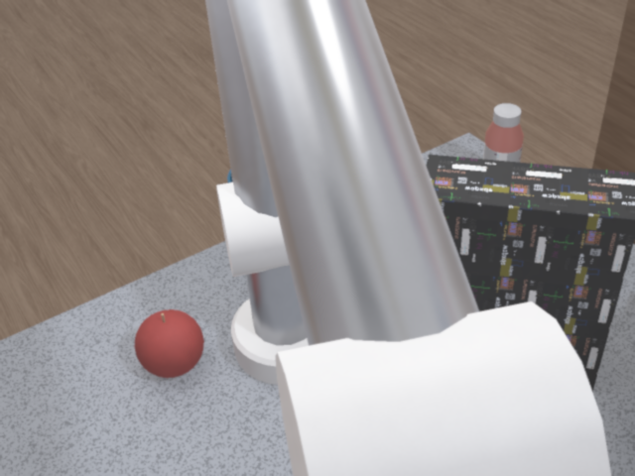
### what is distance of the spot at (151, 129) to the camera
280.1 centimetres

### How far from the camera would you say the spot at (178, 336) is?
77.3 centimetres

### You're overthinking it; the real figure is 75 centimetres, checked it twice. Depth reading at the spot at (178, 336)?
75 centimetres

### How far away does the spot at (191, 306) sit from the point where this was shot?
85.3 centimetres

